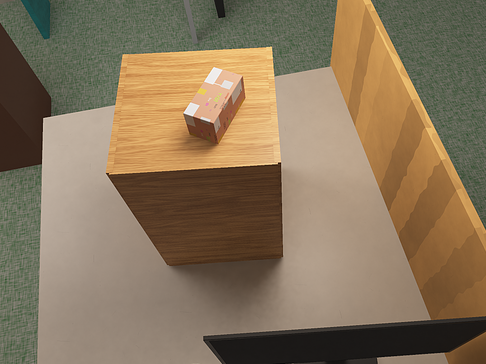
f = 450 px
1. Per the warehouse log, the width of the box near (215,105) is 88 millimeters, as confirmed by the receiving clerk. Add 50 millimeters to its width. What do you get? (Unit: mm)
That would be 138 millimeters.
